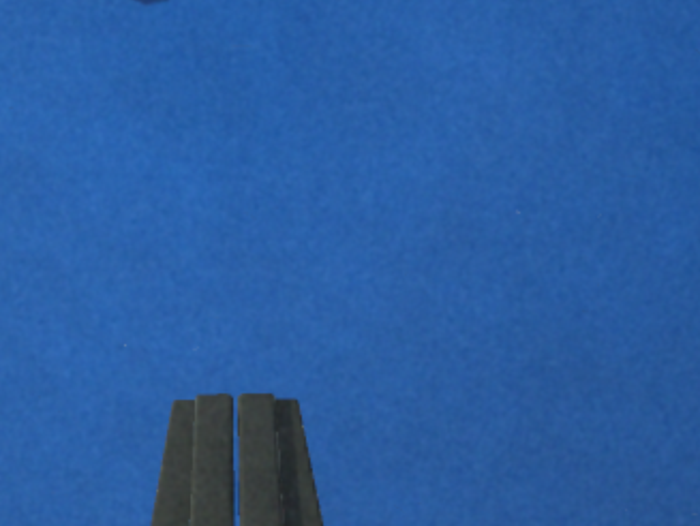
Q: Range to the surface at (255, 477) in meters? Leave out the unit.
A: 0.12
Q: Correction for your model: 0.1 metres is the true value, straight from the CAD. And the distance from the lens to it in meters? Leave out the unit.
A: 0.1
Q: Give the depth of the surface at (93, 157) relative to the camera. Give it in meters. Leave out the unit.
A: 0.29
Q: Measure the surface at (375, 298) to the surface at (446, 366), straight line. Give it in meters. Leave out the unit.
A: 0.04
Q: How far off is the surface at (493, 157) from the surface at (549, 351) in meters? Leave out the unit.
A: 0.08
